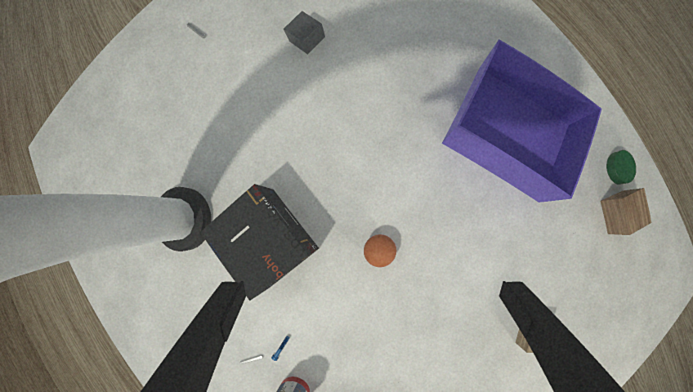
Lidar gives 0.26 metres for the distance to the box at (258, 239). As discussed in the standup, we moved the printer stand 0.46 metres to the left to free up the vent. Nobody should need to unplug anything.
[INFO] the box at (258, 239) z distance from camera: 0.26 metres
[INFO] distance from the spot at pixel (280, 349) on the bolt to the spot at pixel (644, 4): 1.62 metres
